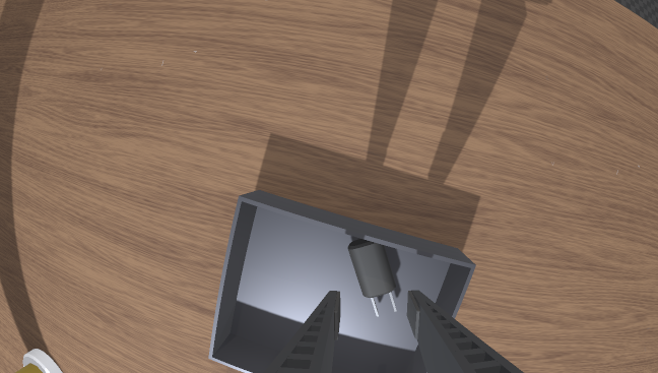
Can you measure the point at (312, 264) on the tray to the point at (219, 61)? It's about 16.2 cm.
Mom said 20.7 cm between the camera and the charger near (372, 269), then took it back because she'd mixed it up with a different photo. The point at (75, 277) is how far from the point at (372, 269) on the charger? Looks like 29 cm.
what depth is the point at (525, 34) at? Approximately 19.9 cm.
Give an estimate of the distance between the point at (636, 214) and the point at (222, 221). Around 34.9 cm, point to point.
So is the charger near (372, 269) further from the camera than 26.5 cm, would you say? no
